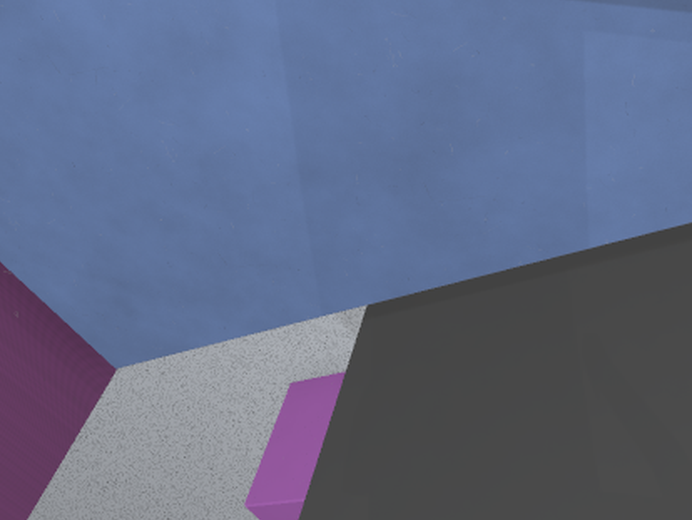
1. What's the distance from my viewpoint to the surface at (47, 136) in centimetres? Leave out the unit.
48
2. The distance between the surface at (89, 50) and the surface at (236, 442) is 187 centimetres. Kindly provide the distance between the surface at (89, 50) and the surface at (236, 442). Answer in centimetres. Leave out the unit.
187
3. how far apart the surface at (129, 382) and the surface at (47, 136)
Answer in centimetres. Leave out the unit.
171
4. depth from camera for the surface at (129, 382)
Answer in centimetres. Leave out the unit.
210
